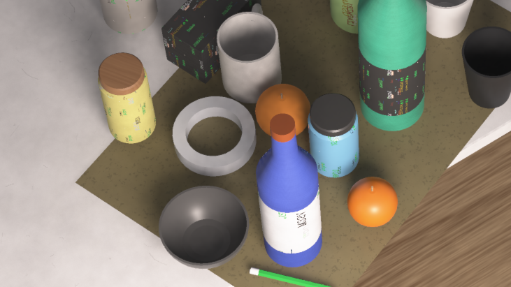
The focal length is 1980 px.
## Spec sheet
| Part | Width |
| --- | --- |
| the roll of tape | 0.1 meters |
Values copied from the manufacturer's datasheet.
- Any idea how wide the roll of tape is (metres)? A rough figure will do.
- 0.1 meters.
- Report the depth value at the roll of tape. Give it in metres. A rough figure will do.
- 2.4 meters.
